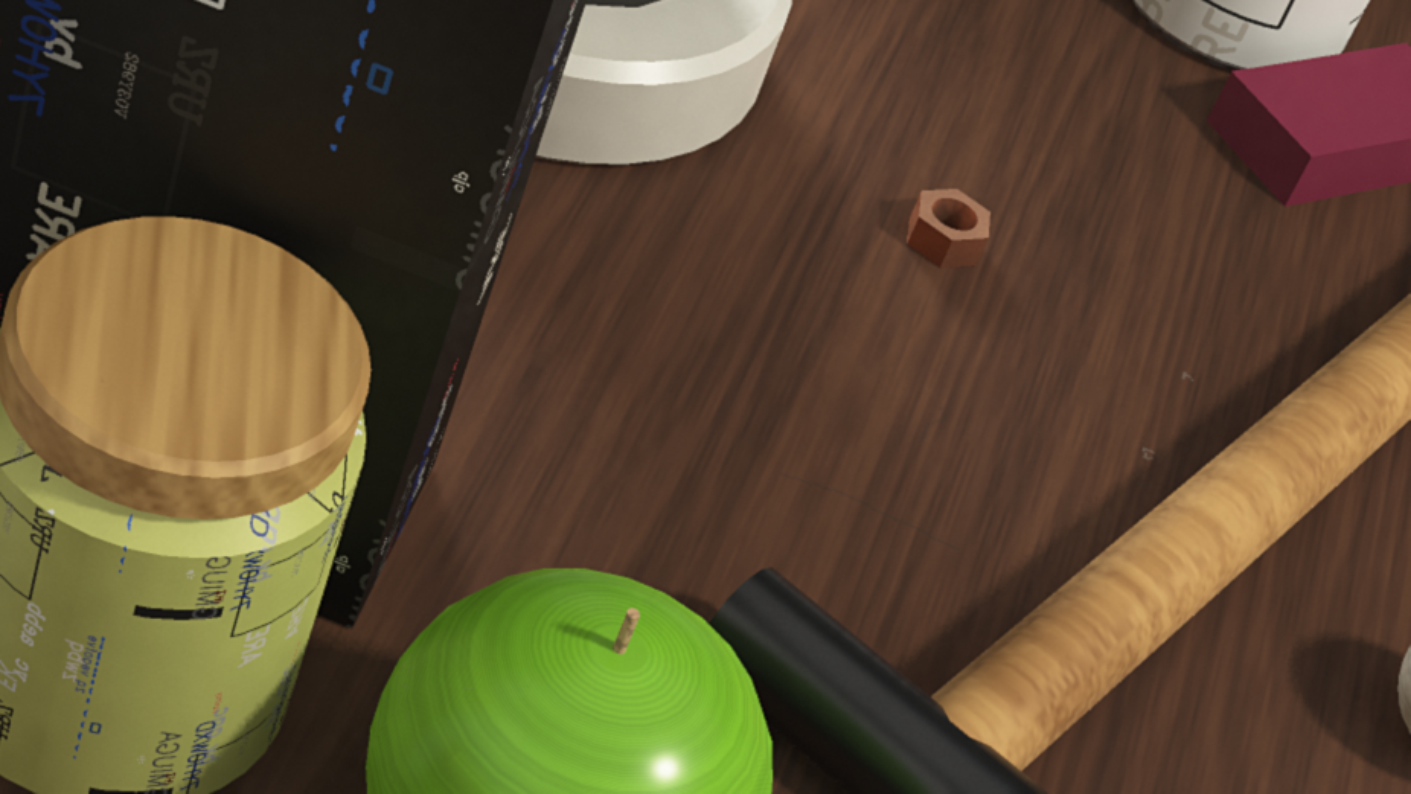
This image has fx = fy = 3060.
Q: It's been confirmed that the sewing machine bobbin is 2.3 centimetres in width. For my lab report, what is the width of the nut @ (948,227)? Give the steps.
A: Depth: about 80.3 cm
Edge pixels: (913, 212), (984, 244)
Size in pixels = sqrt((984 - 913)^2 + (244 - 212)^2) = 78 px
Physical size = depth * size in pixels / focal length = 80.3 * 78 / 3060 = 2.0 cm
